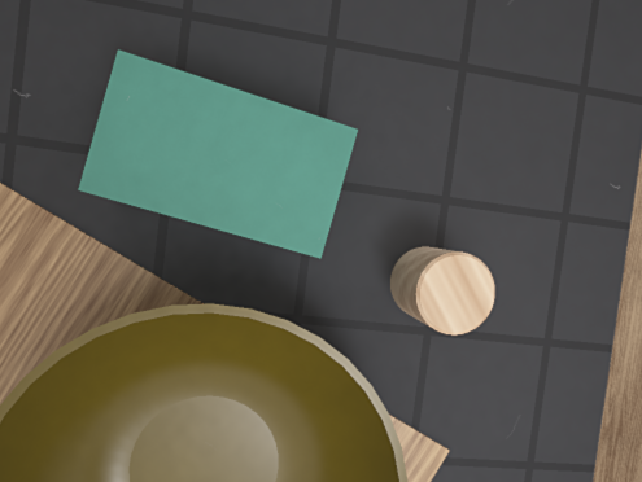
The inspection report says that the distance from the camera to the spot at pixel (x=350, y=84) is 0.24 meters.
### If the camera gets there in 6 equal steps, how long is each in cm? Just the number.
4

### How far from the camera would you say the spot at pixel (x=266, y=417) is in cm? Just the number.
23.5

